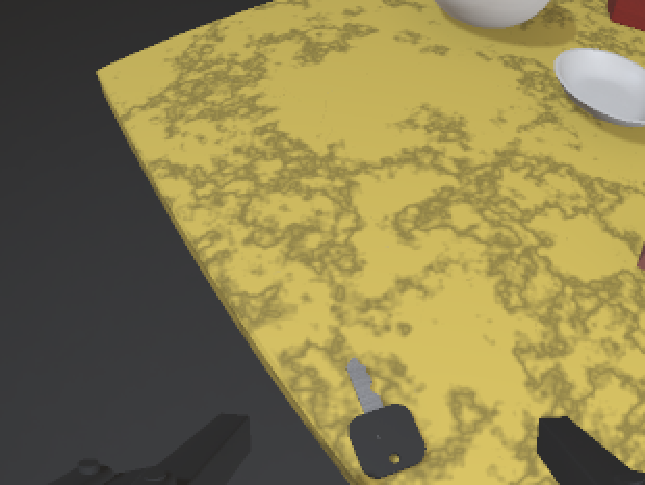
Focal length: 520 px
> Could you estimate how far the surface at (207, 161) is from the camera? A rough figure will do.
0.28 m
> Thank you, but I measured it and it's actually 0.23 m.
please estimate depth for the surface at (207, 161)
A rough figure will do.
0.23 m
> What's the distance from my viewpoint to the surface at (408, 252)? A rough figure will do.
0.19 m
